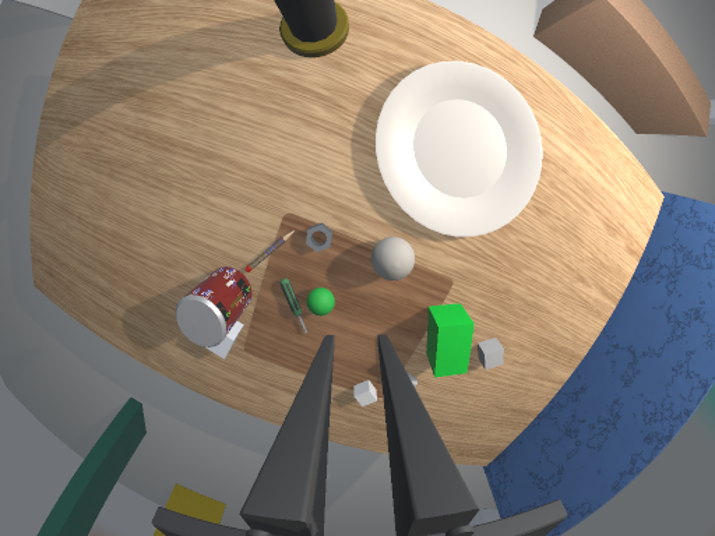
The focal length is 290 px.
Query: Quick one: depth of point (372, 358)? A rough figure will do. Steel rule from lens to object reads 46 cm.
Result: The stated value is 46 cm.
